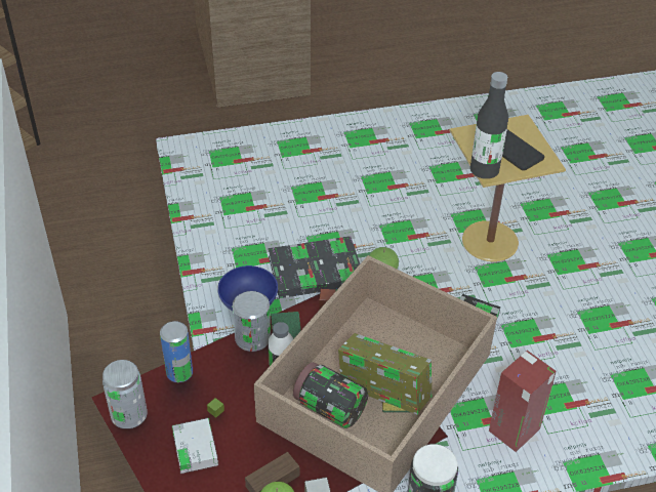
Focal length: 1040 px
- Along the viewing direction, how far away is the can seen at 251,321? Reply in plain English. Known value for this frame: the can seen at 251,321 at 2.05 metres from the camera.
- The camera is separated from the can seen at 251,321 by 2.05 metres.
